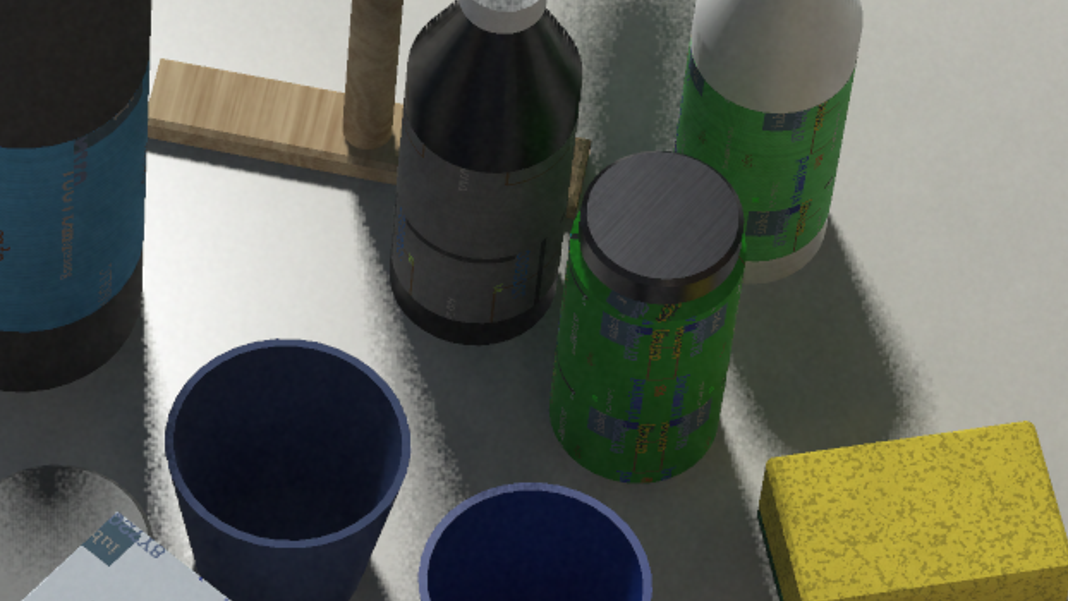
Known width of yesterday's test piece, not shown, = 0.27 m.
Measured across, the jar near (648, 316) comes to 0.06 m.
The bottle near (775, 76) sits 2.45 m from the camera.
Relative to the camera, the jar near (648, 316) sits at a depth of 2.42 m.
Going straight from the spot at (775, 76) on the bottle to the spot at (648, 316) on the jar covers 0.1 m.
